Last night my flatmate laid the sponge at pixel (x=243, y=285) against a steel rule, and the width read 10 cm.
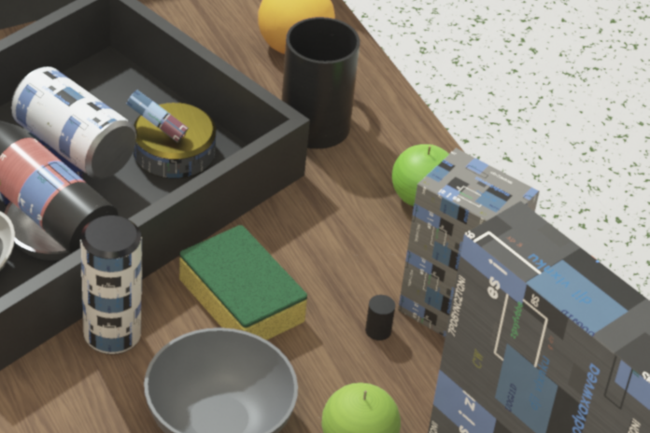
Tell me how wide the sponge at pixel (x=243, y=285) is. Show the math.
Physical size = 10.0 cm (from the question)
So the width is 10.0 cm.
